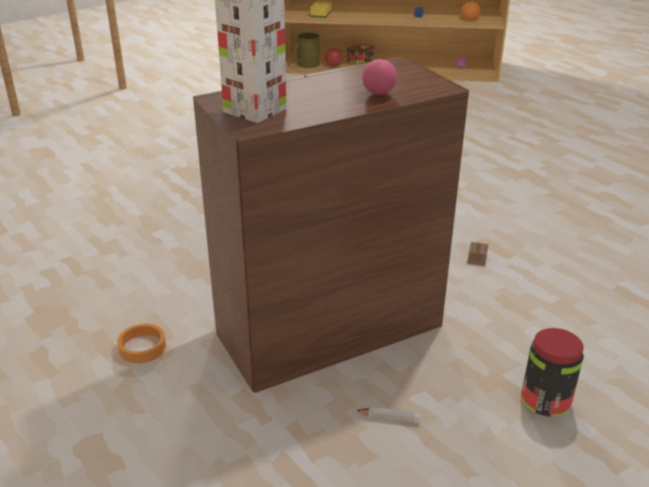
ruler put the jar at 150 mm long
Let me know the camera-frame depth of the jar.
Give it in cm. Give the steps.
True size = 15.0 cm (given)
Edges: (541, 414), (562, 329)
Size in the image = √((562 − 541)² + (414 − 329)²) = 88 px
Focal length ≈ 740 px
Depth = focal length × true size ÷ size in the image = 740 × 15.0 ÷ 88 = 126.1 cm
